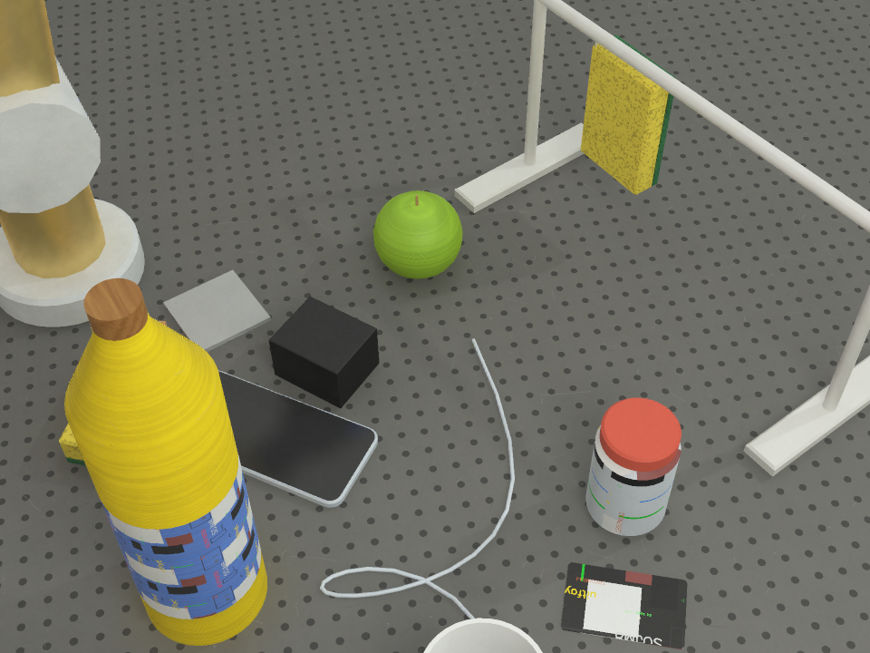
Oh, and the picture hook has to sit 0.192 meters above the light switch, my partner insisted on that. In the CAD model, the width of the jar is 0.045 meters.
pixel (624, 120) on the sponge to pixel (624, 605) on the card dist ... 0.309 meters.
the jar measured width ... 0.045 meters.
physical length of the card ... 0.067 meters.
